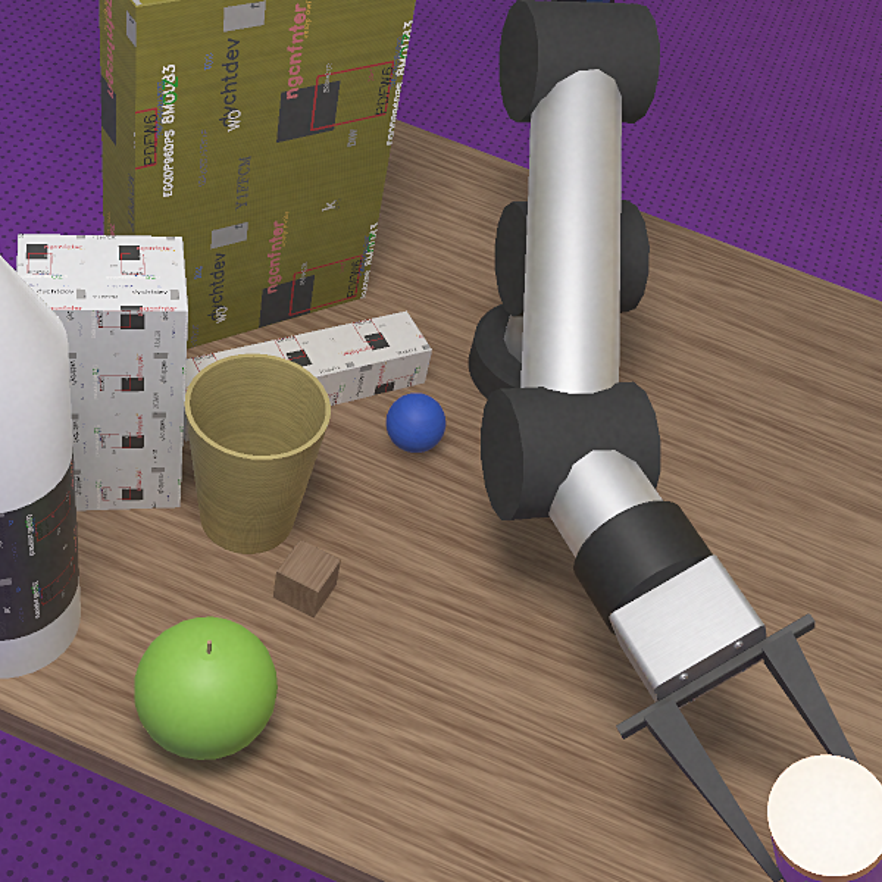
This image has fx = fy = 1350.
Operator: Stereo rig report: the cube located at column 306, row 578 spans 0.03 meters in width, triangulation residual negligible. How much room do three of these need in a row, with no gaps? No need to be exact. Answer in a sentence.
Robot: That would be 0.09 meters.
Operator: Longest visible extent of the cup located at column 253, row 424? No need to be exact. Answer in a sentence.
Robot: The span of the cup located at column 253, row 424 along its longest direction is 0.11 meters.
